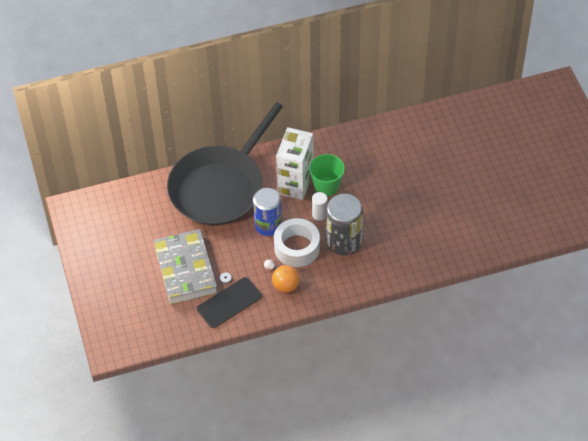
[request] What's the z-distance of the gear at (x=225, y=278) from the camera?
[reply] 3.77 meters
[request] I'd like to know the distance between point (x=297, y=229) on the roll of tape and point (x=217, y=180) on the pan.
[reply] 0.26 meters
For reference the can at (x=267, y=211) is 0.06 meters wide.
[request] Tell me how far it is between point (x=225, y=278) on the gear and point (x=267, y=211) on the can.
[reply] 0.18 meters
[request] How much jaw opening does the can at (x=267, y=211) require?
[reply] 0.06 meters
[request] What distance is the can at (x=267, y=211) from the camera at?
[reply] 3.51 meters
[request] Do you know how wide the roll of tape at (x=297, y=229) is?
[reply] 0.1 meters
